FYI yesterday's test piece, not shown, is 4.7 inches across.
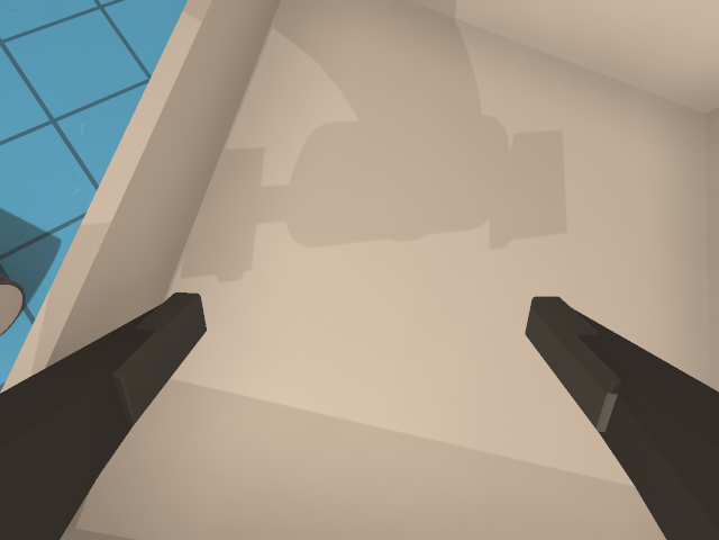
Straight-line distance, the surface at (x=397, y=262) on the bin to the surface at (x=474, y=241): 1.4 inches.
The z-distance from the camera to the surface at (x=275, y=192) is 5.7 inches.
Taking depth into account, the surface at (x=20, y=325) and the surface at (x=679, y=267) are 10.8 inches apart.
